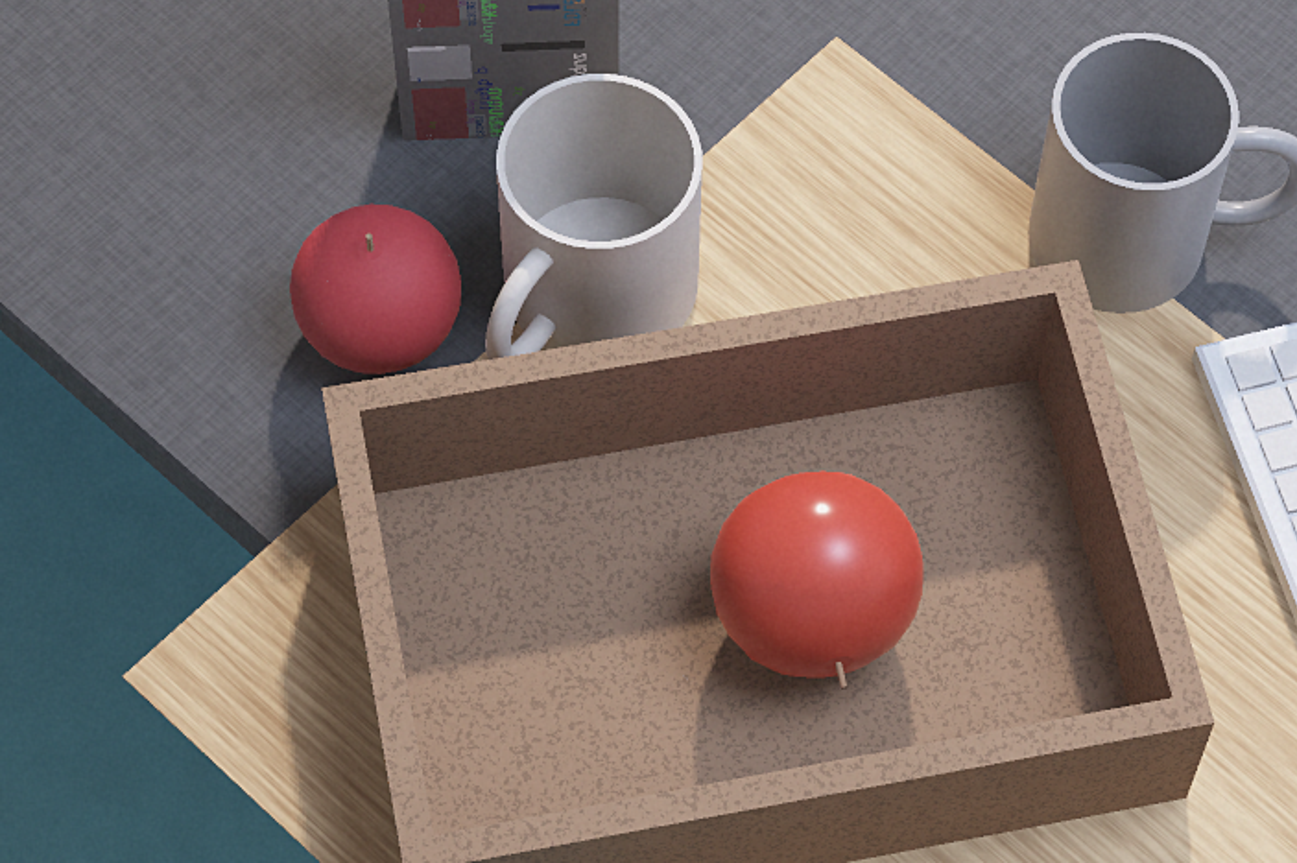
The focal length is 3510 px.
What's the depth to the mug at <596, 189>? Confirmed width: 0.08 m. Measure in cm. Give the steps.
Actual size = 8.0 cm (from the question)
Edge pixels: (501, 215), (700, 221)
Apparent size = √((700 - 501)² + (221 - 215)²) = 199 px
Distance from the camera = focal length × actual size / apparent size = 3510 × 8.0 / 199 = 141.1 cm
